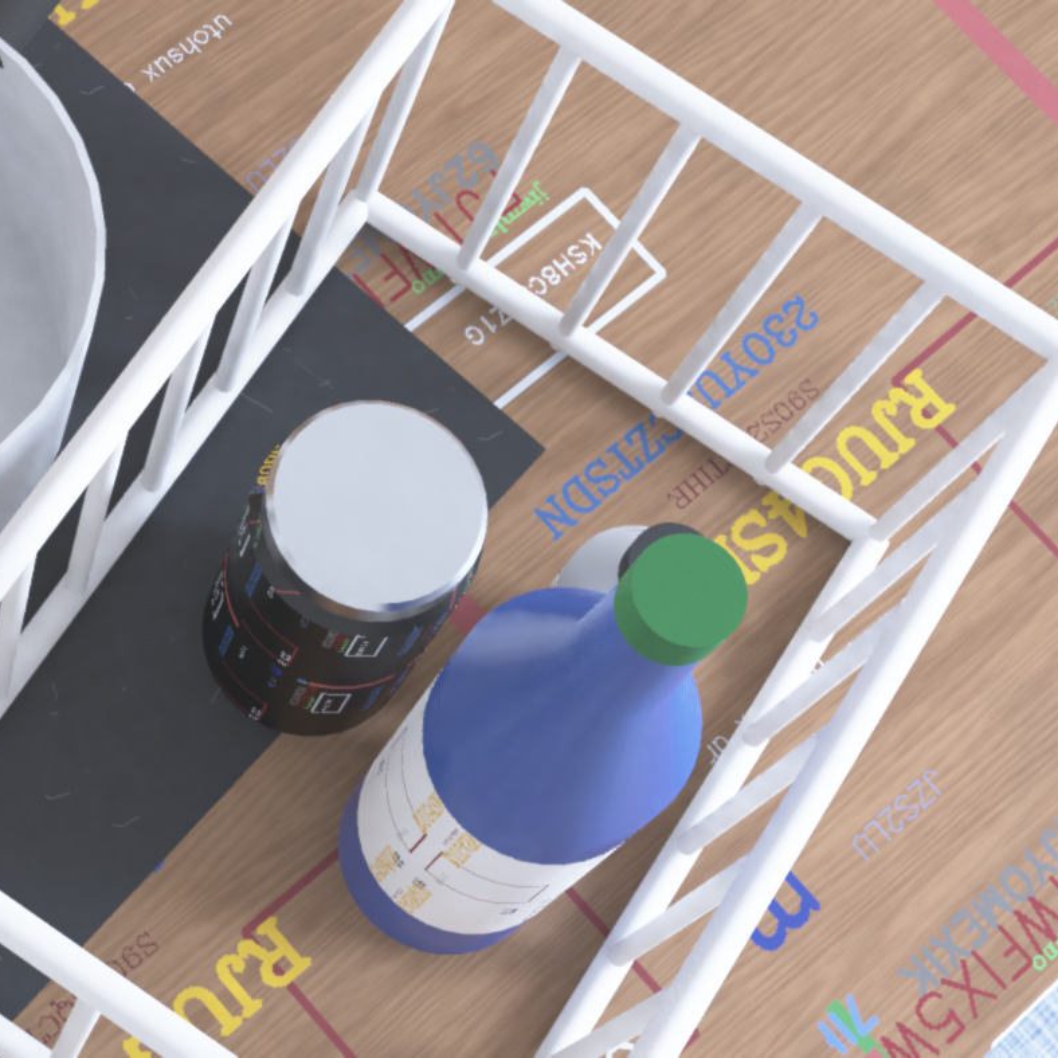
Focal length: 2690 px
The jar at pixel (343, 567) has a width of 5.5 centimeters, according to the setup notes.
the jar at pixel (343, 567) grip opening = 5.5 centimeters
